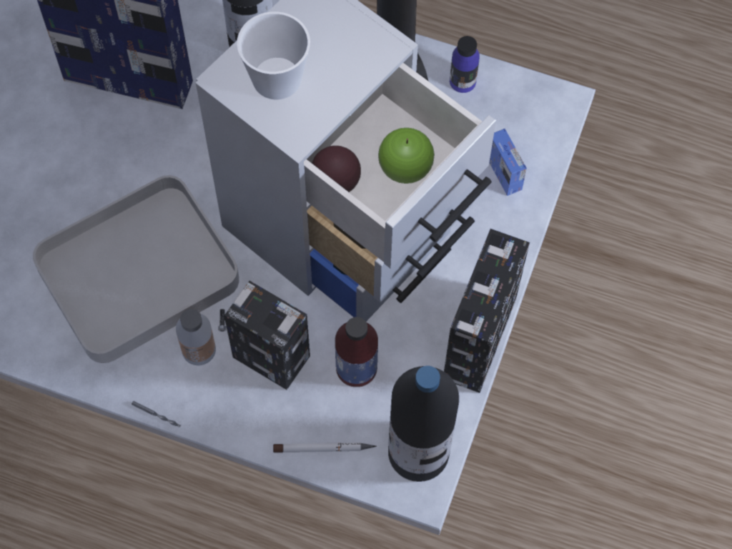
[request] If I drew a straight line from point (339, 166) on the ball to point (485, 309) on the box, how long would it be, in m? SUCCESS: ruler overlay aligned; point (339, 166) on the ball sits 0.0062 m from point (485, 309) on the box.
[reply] I think there's been a mix-up: it looks like 0.28 m, not 0.0062 m.
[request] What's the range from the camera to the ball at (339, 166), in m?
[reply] roughly 1.99 m
